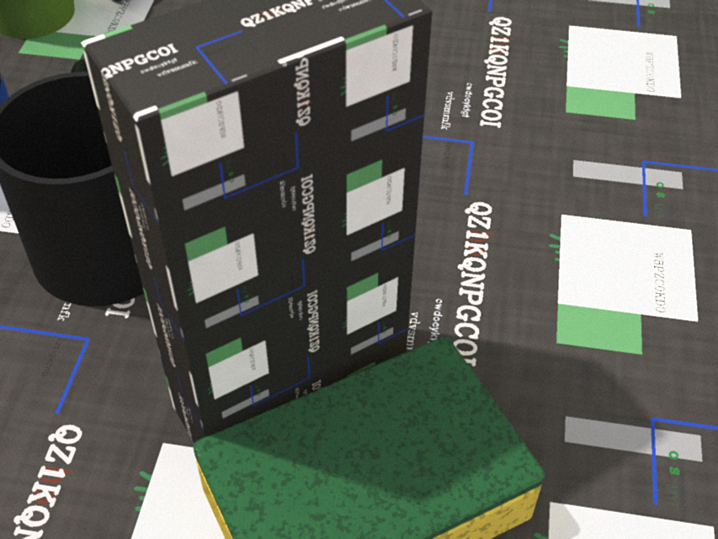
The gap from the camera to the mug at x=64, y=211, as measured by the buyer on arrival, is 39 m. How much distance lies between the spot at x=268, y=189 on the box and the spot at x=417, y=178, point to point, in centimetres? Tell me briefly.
5.9 centimeters
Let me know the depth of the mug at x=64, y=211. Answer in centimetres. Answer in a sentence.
I think there's been a mix-up: it looks like 39.4 centimeters, not 39 m.
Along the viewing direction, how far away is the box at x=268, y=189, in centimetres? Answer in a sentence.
I'd say 28.9 centimeters.
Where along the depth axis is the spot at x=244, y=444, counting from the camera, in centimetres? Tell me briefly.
35.8 centimeters or so.
